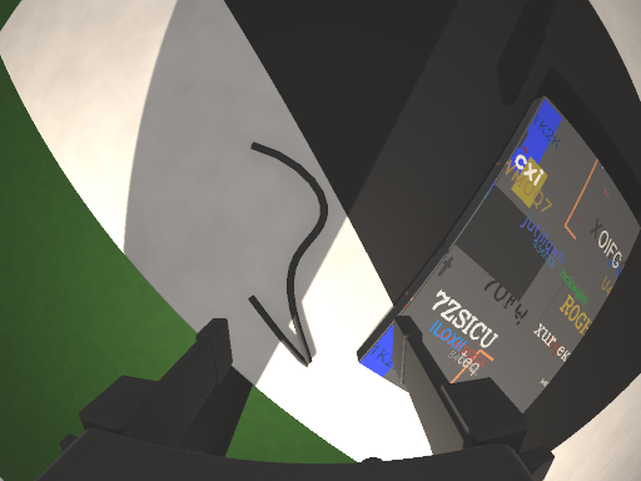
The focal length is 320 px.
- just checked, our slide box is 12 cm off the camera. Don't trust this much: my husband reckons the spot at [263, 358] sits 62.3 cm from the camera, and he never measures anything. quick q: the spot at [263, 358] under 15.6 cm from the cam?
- No.
